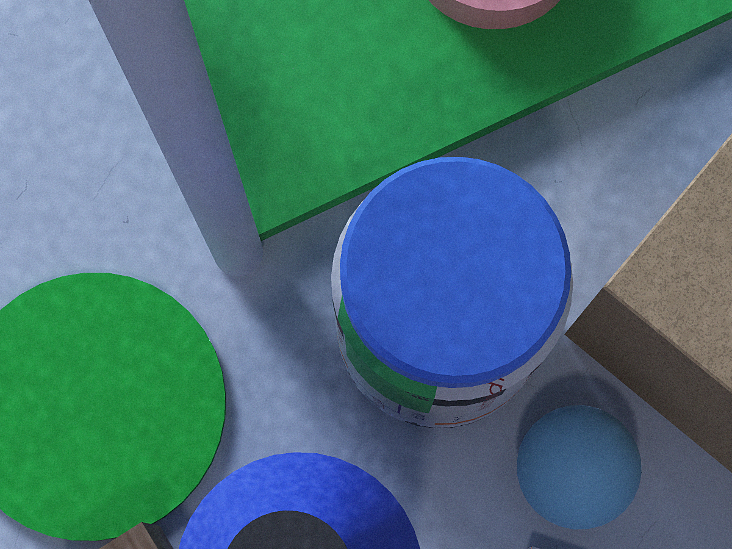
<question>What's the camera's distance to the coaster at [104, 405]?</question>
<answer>54.1 centimetres.</answer>
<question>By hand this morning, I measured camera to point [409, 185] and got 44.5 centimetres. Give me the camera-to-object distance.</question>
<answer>44.5 centimetres.</answer>
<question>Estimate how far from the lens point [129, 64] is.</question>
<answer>32.8 centimetres.</answer>
